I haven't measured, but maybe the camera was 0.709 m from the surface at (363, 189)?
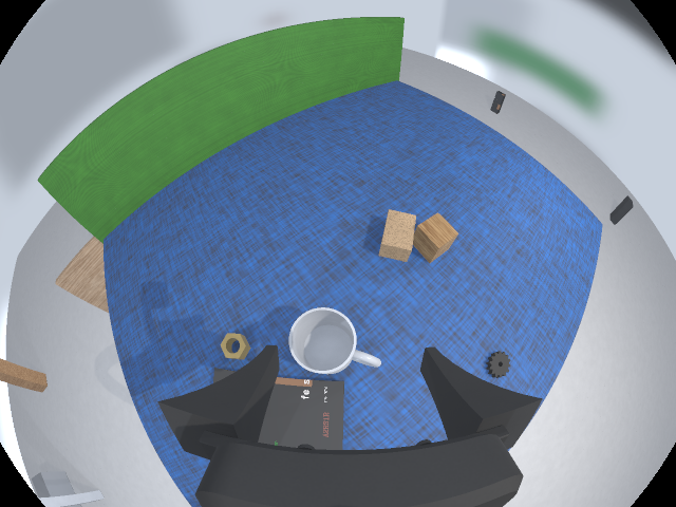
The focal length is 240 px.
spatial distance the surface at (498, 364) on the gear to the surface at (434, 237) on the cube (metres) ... 0.233
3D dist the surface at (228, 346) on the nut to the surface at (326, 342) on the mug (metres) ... 0.154
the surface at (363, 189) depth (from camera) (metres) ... 0.485
